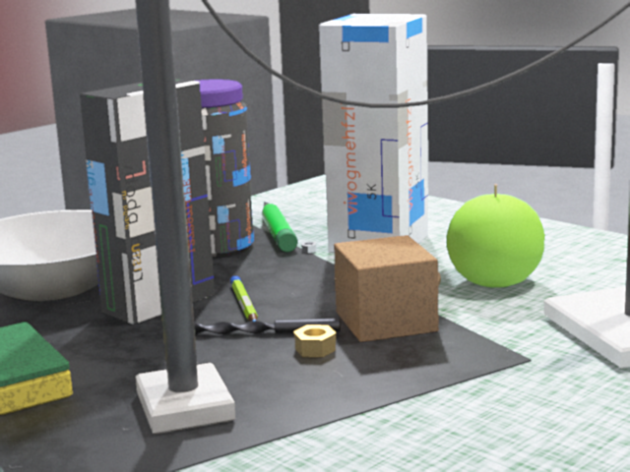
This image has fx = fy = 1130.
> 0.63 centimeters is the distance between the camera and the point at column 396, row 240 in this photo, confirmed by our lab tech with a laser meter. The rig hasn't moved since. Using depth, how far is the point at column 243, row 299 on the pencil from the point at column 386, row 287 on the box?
I get 13.4 centimeters.
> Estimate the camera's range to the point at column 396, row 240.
About 85.9 centimeters, going by the photo. Is 0.63 centimeters a typo?
